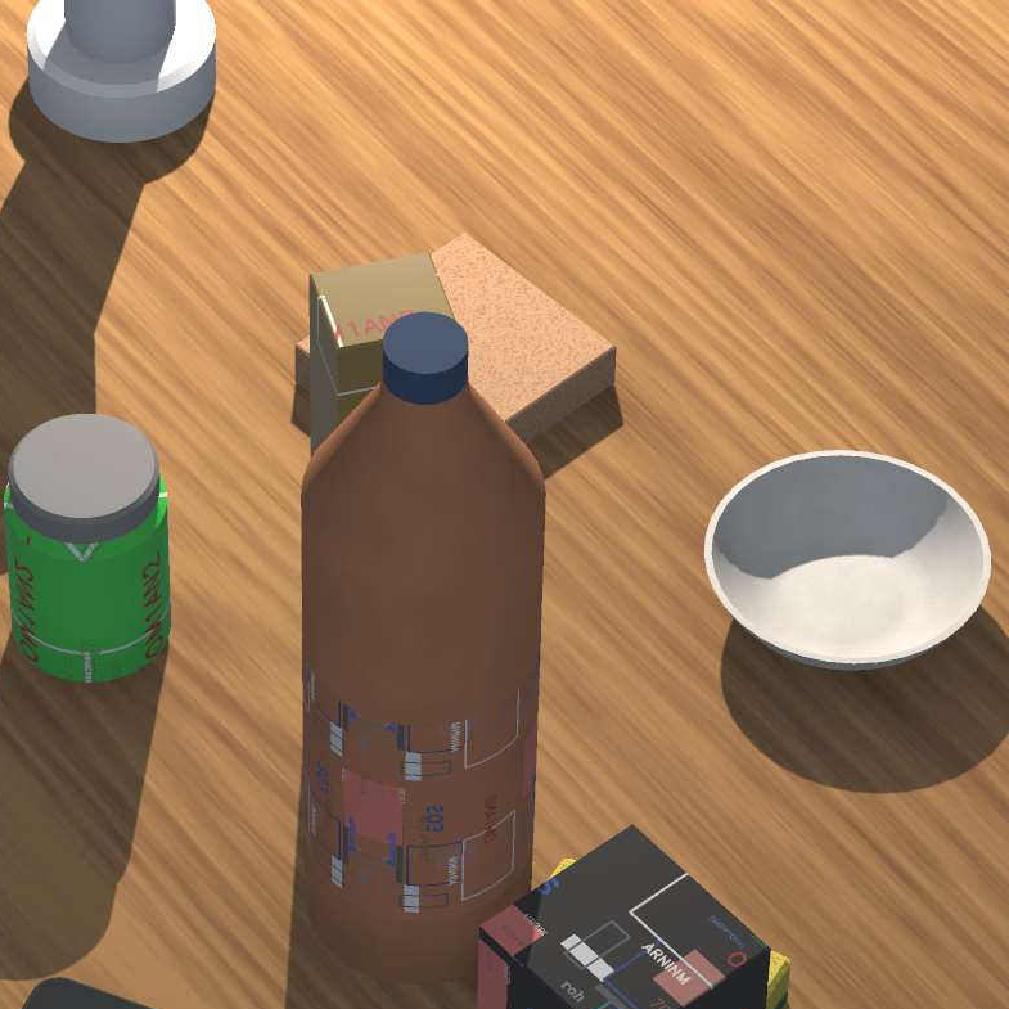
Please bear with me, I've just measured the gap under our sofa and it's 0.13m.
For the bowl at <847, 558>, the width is 0.1m.
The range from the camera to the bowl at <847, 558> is 2.4m.
